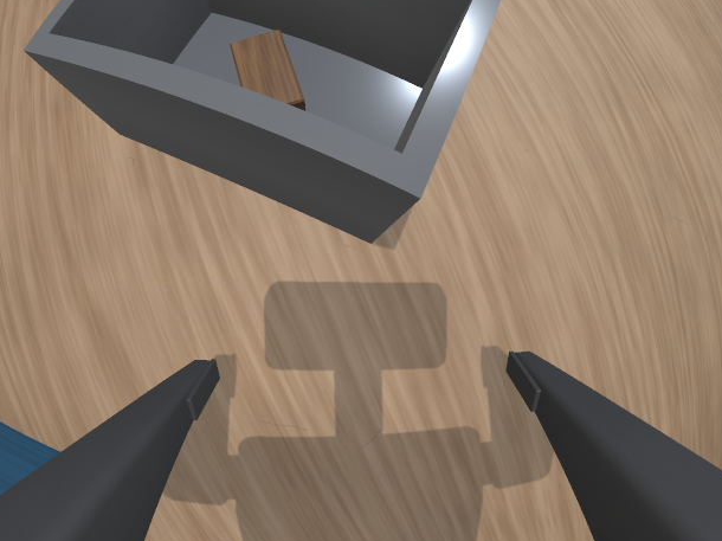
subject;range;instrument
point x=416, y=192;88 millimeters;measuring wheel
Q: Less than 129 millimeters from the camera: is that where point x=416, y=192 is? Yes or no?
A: yes
